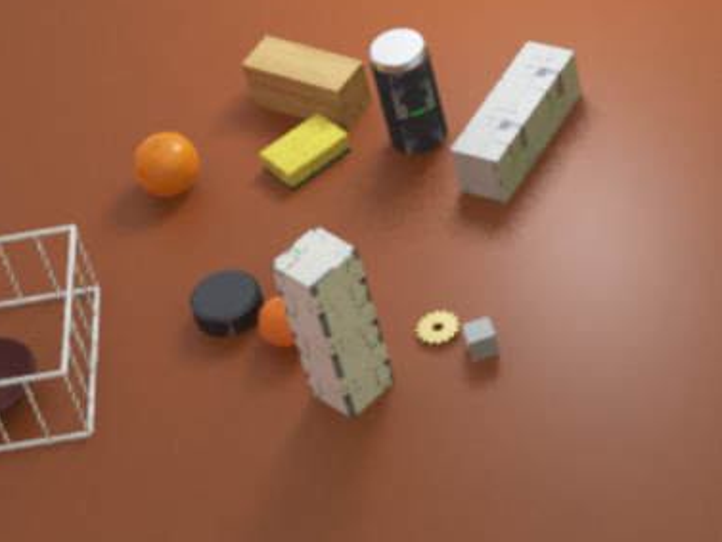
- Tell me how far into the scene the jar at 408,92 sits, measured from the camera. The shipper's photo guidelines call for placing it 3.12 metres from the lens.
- Approximately 3.21 metres
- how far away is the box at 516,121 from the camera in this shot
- Approximately 3.19 metres
